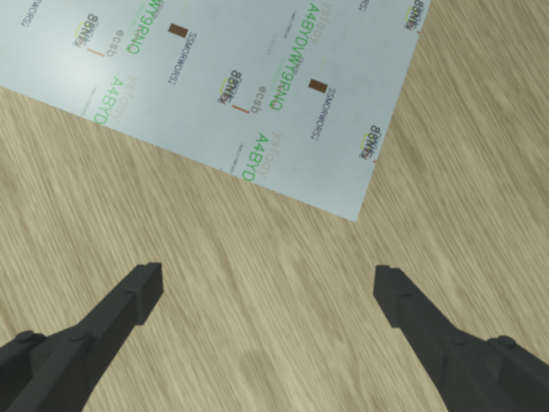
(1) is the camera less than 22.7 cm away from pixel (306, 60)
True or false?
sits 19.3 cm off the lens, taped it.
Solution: True
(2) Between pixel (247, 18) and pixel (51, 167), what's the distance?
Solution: Around 13.2 cm
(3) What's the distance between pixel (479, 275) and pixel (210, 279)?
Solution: Around 14.4 cm
